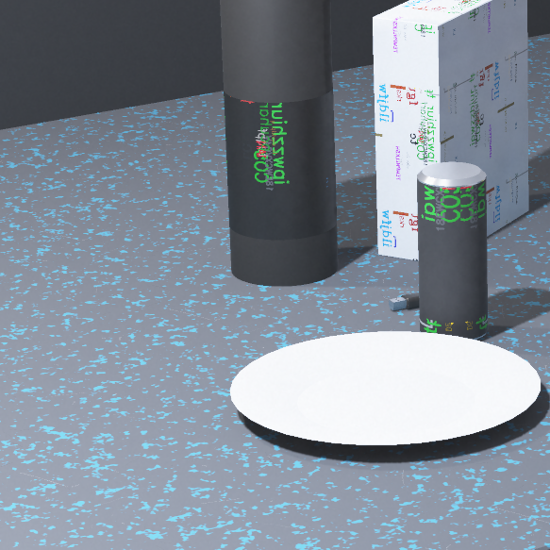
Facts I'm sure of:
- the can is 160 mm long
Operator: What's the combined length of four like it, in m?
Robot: Going by the figure you gave, it's 0.64m.
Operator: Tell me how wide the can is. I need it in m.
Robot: 0.06m
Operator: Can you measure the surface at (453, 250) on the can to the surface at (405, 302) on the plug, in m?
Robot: I get 0.14m.
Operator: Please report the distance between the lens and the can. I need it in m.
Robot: The depth is 2.79m.
